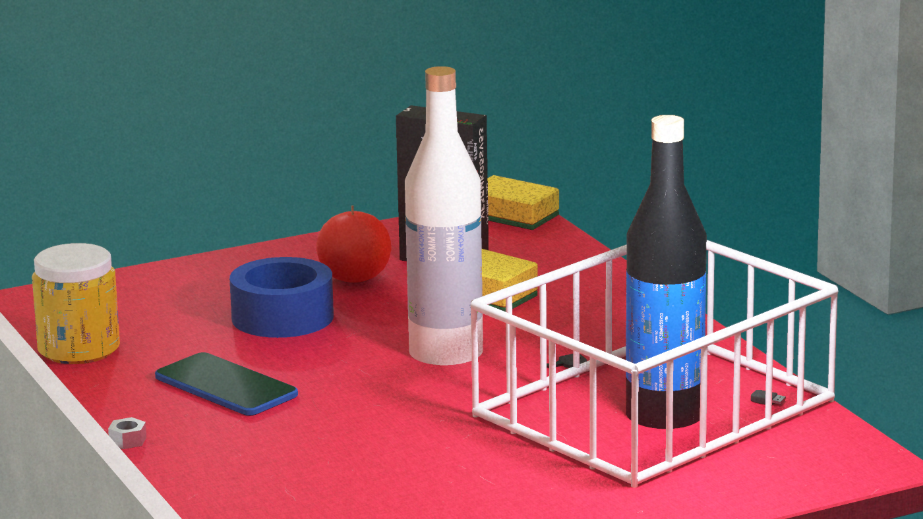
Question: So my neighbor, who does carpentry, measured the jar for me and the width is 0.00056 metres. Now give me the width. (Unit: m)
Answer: That 0.00056 metres doesn't fit this picture. I'd estimate 0.08 metres.

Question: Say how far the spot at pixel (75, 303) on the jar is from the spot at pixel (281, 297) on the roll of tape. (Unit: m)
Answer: 0.22 metres

